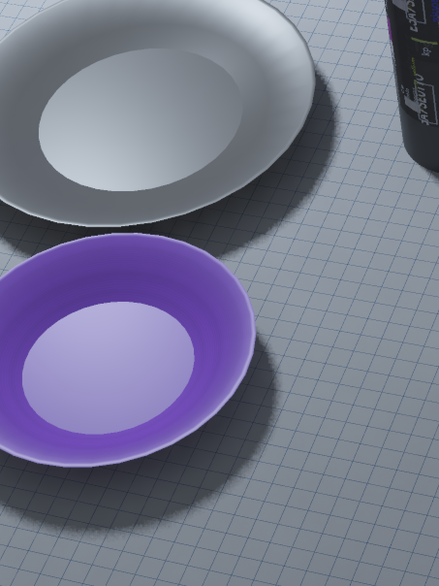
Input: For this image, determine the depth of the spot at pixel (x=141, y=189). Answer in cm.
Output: 155 cm
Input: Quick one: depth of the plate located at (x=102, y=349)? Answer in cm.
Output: 146 cm
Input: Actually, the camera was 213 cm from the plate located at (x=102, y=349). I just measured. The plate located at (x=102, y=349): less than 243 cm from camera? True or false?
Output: true
